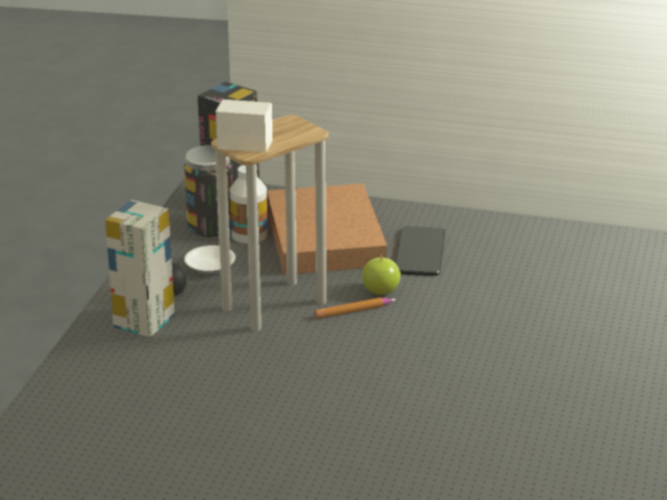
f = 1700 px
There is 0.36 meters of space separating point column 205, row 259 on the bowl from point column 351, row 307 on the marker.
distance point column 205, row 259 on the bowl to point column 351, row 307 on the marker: 0.36 meters
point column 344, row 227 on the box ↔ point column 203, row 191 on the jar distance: 0.3 meters
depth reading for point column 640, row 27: 3.77 meters
